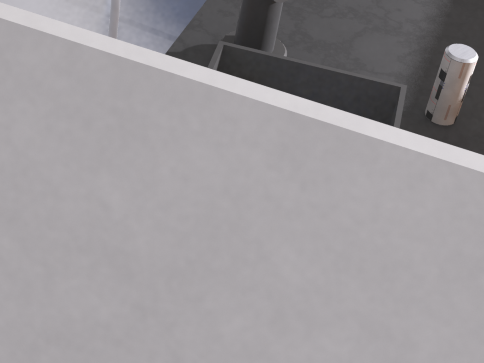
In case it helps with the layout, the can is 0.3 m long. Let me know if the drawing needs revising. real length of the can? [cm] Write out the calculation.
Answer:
Real size = 30.0 cm (from the question)
So the length is 30.0 cm.
